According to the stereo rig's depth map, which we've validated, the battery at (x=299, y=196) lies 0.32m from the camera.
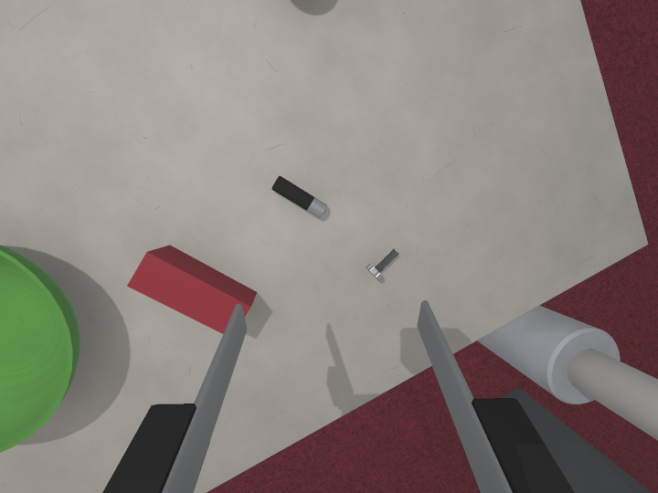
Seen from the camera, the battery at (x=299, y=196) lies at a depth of 0.32m.
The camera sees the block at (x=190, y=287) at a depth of 0.28m.
